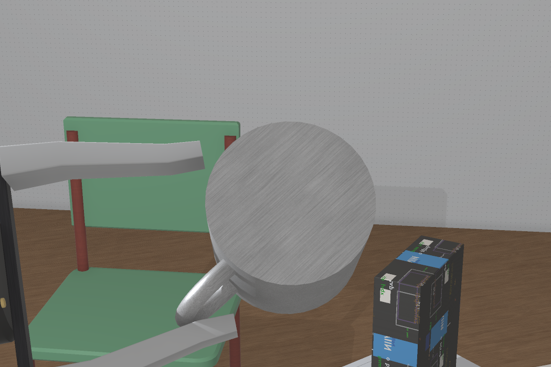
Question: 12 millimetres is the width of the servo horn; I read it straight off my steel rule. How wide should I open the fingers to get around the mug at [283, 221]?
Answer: 77 millimetres.

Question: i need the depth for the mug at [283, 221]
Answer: 461 millimetres.

